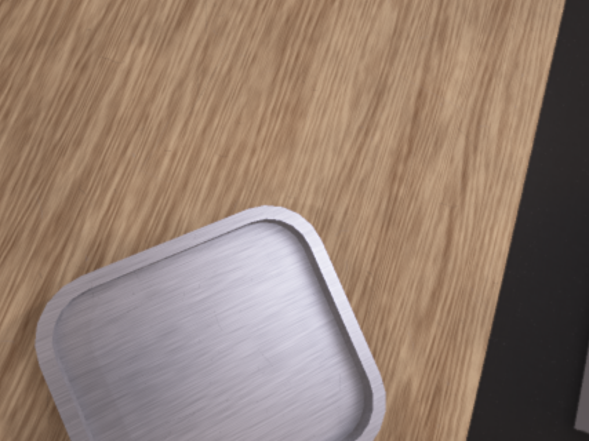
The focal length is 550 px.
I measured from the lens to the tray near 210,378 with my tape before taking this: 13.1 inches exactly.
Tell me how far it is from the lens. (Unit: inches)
The answer is 13.1 inches.
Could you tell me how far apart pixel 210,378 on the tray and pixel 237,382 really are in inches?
0.7 inches
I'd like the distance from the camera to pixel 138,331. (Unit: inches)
That's 12.8 inches.
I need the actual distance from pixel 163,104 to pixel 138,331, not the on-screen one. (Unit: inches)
5.6 inches
